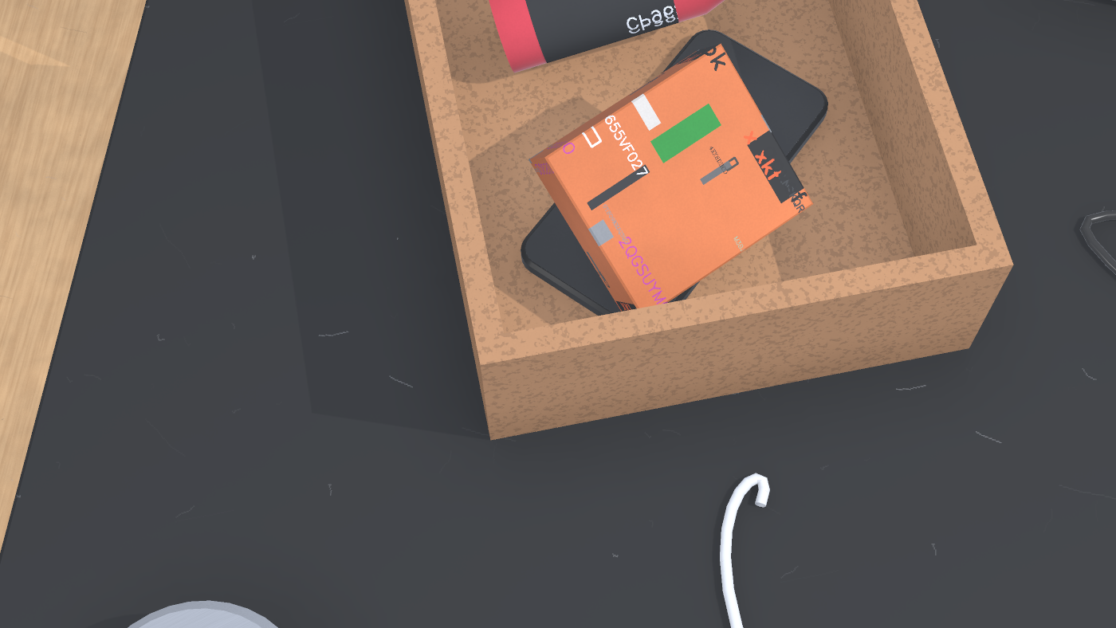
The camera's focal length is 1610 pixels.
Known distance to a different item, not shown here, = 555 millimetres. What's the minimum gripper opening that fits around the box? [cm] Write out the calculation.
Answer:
Depth ≈ 63.8 cm
Endpoints: (579, 242), (765, 122)
Apparent span = √((765 - 579)² + (242 - 122)²) = 221 px
Physical span = depth · apparent span / focal length = 63.8 · 221 / 1610 = 8.8 cm
